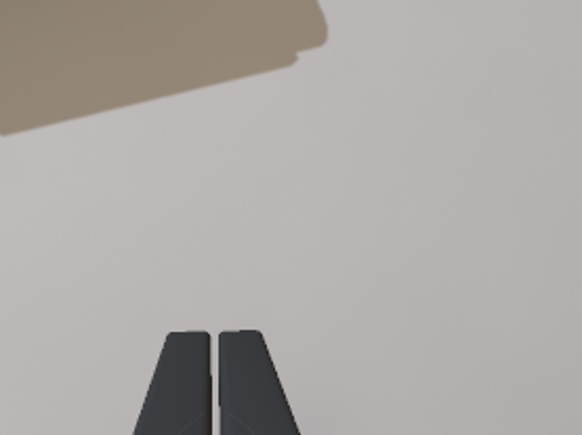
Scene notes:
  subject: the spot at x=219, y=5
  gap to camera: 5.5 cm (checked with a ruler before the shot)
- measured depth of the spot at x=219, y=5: 5.5 cm
